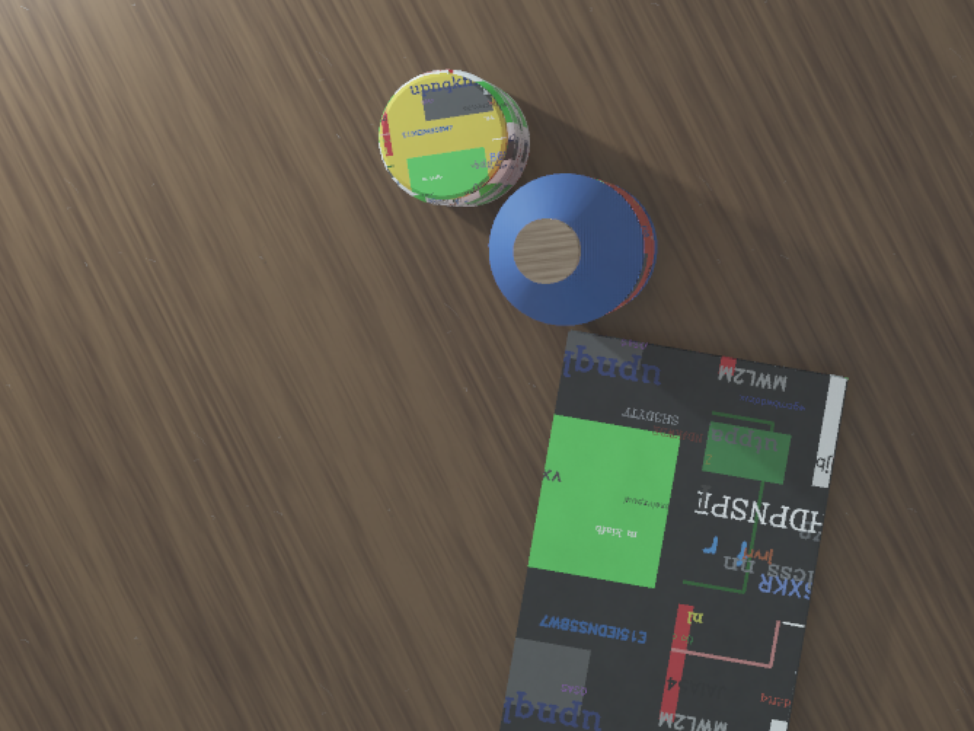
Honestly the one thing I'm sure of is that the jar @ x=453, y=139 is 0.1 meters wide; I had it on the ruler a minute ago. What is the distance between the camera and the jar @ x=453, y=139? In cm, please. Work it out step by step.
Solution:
Physical size = 10.0 cm (as stated)
Edges: (379, 138), (529, 138)
Size in pixels = 529 - 379 = 150 px
Focal length ≈ 2850 px
Distance = focal length * physical size / size in pixels = 2850 * 10.0 / 150 = 190.0 cm
